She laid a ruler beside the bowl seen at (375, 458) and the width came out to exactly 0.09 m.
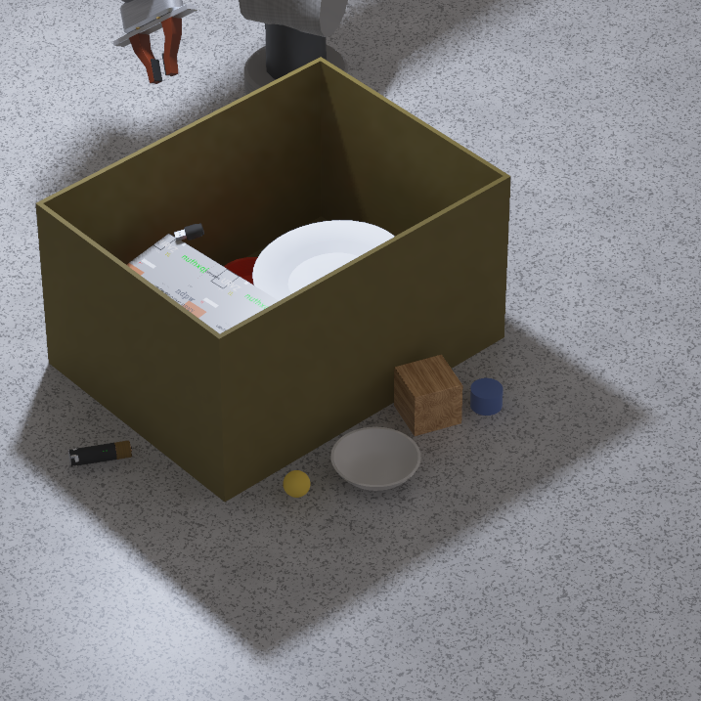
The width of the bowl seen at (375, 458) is 0.09 m.
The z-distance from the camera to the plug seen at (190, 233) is 3.2 m.
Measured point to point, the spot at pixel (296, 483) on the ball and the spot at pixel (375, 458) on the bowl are 0.1 m apart.
